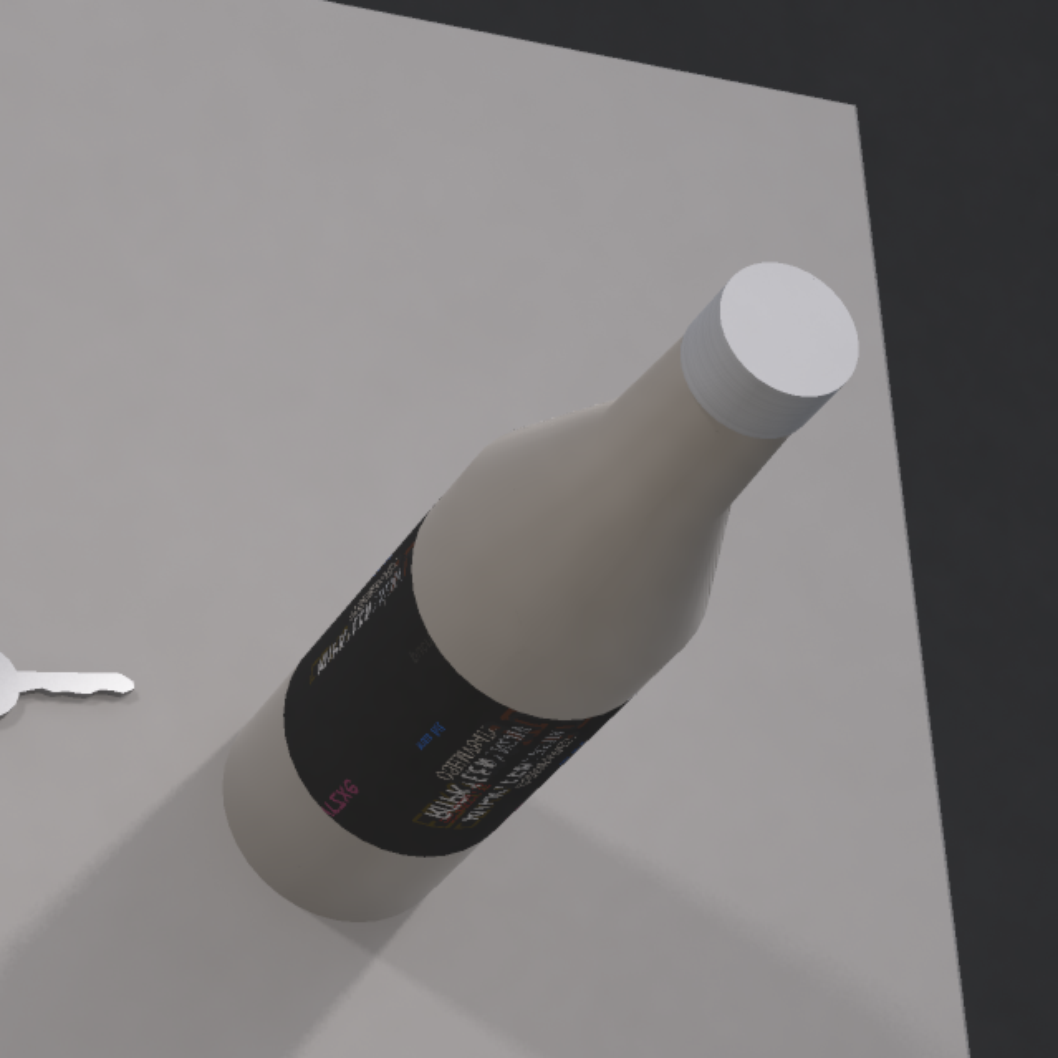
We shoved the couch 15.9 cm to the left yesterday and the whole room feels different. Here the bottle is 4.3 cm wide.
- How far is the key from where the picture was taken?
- Approx. 71.8 cm.
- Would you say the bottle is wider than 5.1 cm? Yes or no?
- No.
